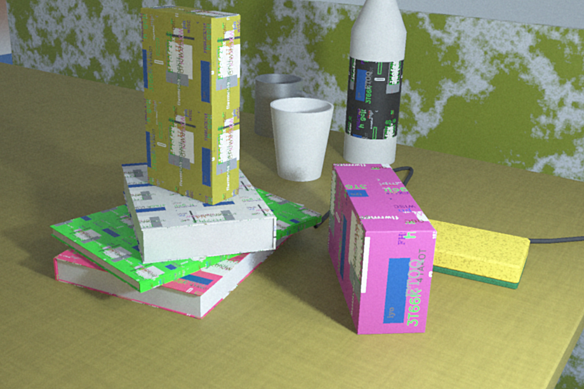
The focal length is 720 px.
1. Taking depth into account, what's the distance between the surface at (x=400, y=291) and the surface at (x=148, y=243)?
227 millimeters
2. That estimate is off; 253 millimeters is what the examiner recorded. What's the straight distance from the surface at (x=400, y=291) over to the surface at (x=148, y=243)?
253 millimeters
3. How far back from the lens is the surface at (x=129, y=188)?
811 millimeters
